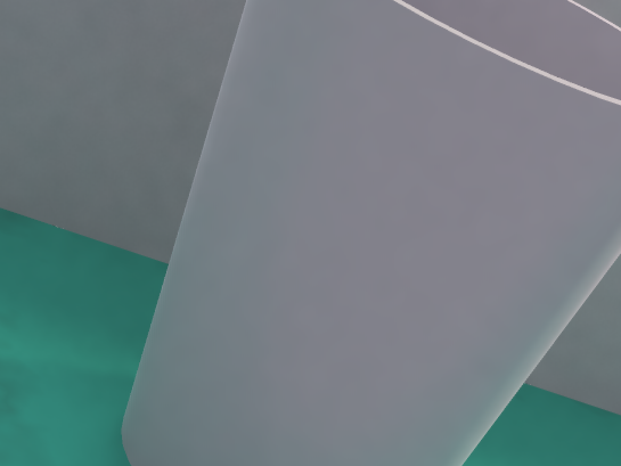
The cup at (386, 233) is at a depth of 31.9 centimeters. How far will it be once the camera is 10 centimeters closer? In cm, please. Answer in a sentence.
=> That comes to 21.9 centimeters.
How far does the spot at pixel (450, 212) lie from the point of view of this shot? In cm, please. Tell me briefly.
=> 31.5 centimeters.
